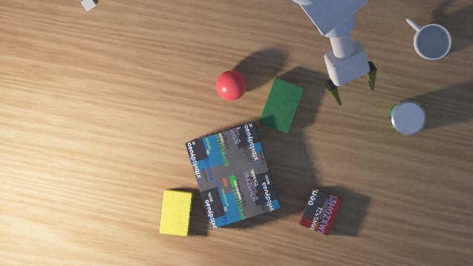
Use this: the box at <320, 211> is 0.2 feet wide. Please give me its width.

0.2 feet

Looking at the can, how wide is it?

0.2 feet

